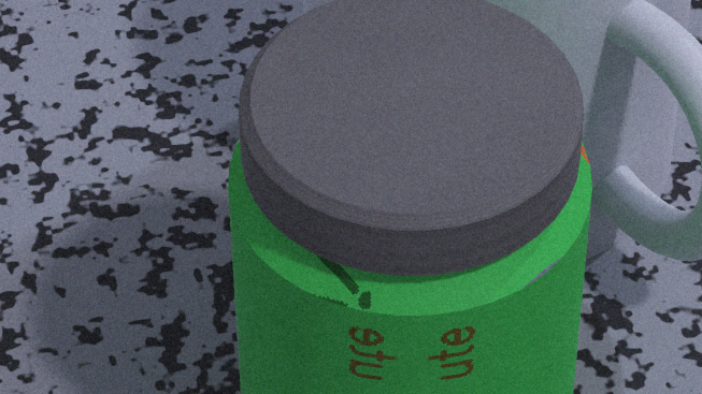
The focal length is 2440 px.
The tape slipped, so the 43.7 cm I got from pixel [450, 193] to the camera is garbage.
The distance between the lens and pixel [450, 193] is 39.4 cm.
